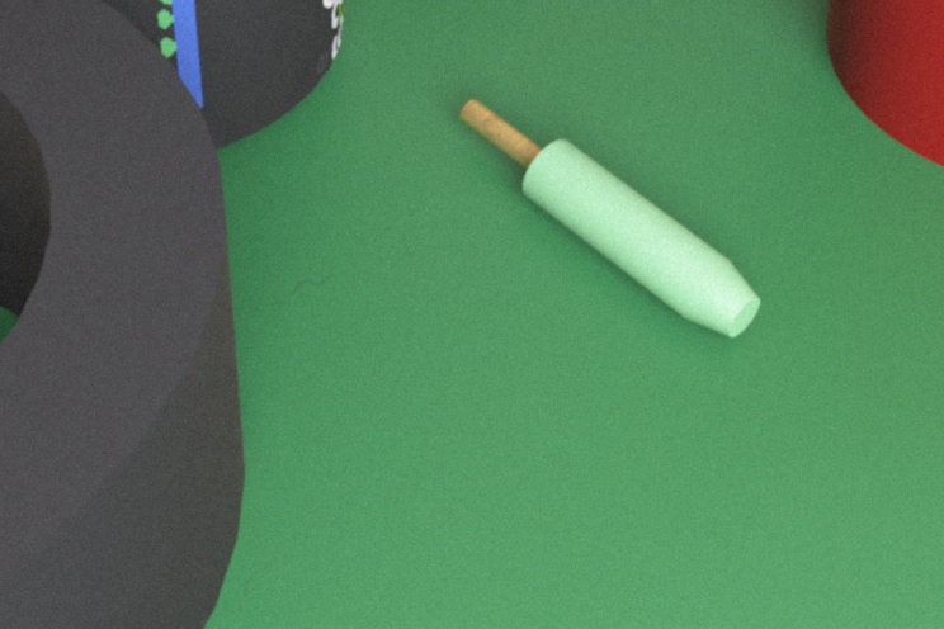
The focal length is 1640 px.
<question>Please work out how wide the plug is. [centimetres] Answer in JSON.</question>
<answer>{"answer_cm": 1}</answer>
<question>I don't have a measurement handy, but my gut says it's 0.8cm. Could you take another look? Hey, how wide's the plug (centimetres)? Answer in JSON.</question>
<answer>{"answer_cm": 1}</answer>
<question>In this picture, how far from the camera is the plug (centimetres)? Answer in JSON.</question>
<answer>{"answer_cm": 24.2}</answer>
